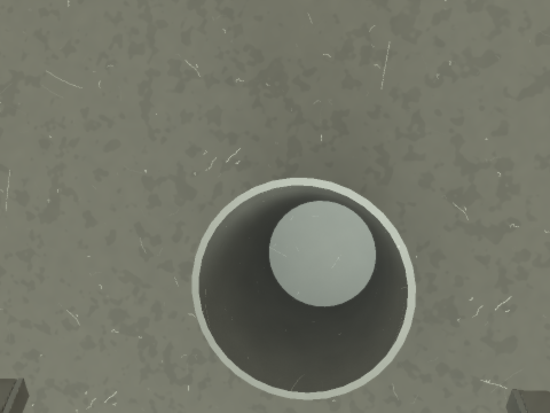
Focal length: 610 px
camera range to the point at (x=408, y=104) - 32.1 centimeters
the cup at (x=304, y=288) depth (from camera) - 33.6 centimeters
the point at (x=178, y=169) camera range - 34.6 centimeters
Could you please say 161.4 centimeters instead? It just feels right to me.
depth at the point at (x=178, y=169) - 34.6 centimeters
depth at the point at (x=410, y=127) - 32.2 centimeters
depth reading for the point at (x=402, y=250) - 23.9 centimeters
